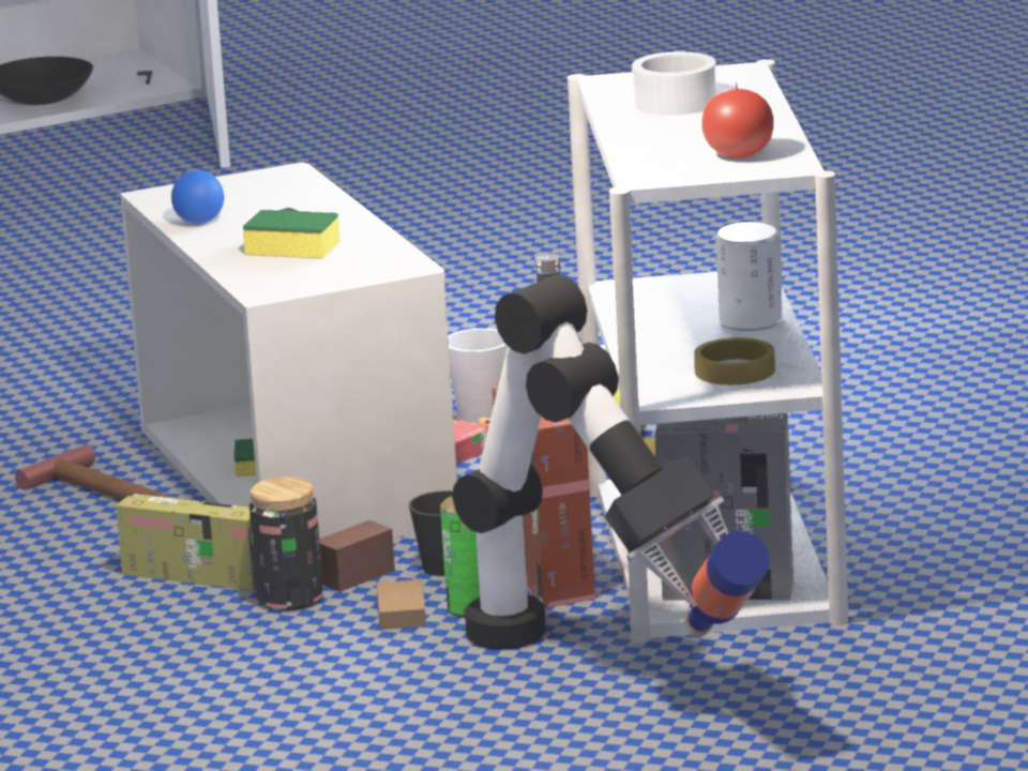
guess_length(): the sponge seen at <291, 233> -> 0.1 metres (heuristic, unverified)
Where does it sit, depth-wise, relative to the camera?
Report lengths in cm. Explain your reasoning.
True span: about 11.6 cm
Edge pixels: (243, 231), (339, 236)
Span in the image = sqrt((339 - 243)^2 + (236 - 231)^2) = 96 px
Focal length: about 4290 px
Distance from the camera = focal length * true span / span in the image = 4290 * 11.6 / 96 = 518.4 cm
